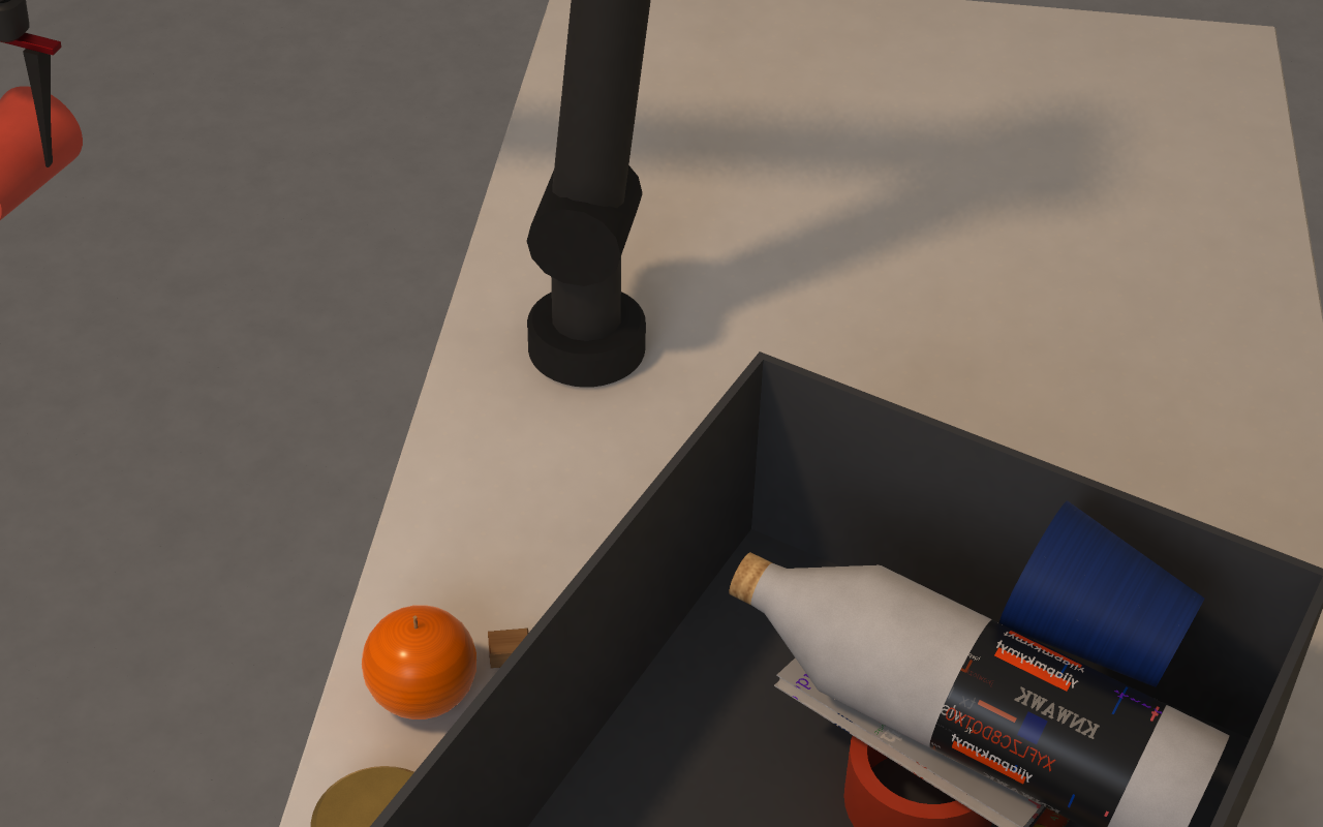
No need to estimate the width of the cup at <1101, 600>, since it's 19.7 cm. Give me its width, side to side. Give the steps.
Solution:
Real size = 19.7 cm (from the question)
So the width is 19.7 cm.
